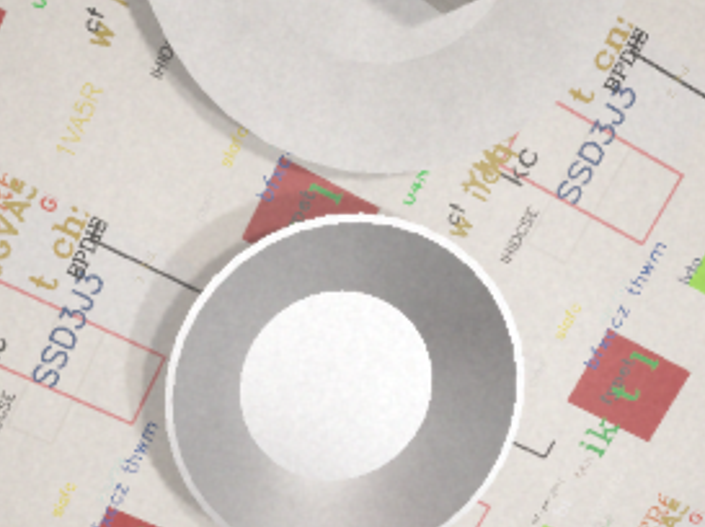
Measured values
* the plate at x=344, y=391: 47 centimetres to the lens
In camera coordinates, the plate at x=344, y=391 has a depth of 47 centimetres.
